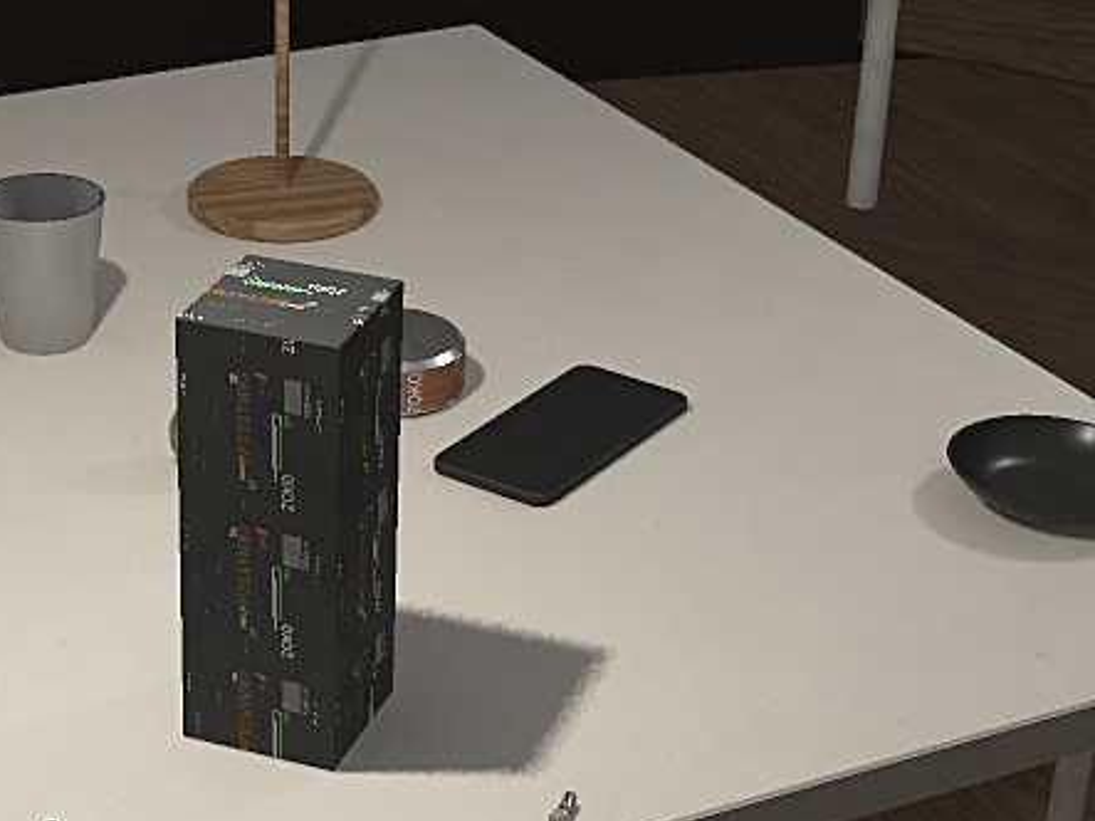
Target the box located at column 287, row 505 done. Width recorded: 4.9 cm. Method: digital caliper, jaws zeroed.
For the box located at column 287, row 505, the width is 4.9 cm.
